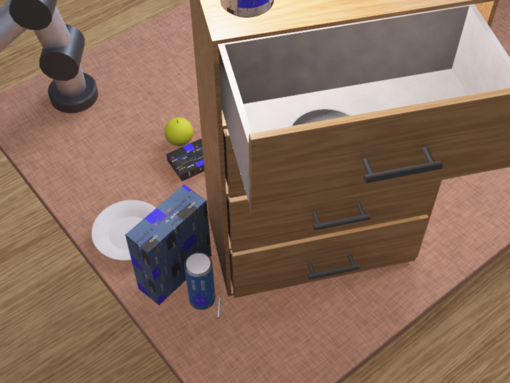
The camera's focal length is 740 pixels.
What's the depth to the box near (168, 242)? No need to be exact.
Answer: 1.4 m
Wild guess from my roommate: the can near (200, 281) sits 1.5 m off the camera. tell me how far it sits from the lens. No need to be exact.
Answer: 1.4 m
